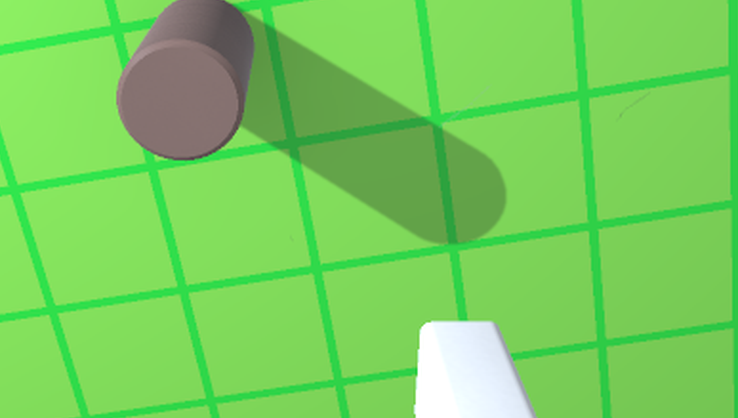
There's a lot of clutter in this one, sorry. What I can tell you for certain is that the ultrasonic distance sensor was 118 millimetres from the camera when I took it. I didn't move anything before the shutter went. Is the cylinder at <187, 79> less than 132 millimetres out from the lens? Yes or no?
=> No
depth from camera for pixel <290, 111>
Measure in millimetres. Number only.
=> 234
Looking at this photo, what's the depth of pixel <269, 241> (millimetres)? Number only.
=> 250
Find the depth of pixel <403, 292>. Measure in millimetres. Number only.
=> 261
